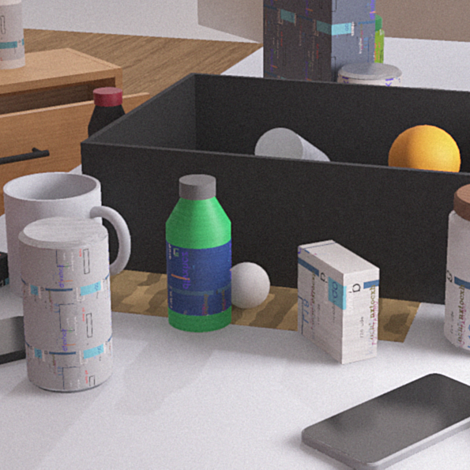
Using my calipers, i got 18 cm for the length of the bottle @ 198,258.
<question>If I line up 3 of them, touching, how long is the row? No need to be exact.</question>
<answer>That would be 54 cm.</answer>
